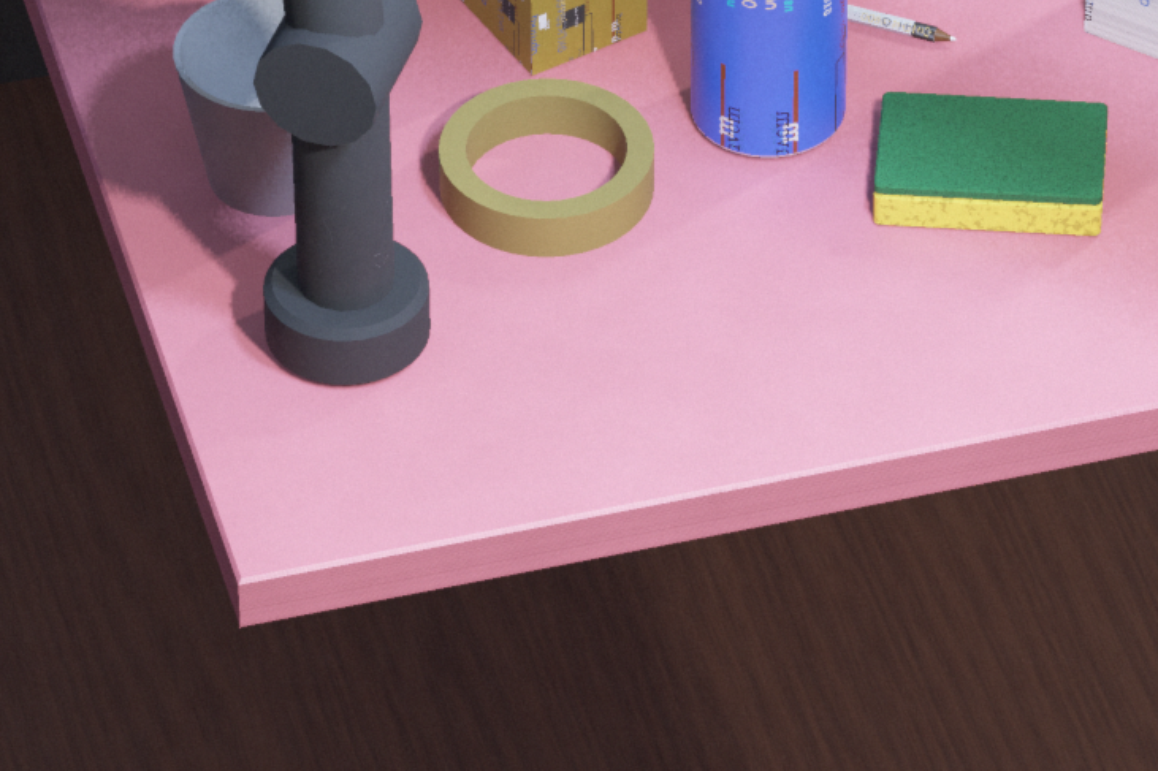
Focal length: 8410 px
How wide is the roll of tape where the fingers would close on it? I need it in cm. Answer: In reality, the roll of tape is 10 cm wide.
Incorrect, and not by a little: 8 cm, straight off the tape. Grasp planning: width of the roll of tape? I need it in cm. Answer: In reality, the roll of tape is 8 cm wide.
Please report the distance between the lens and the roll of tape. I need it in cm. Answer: The distance from the camera to the roll of tape is 313 cm.
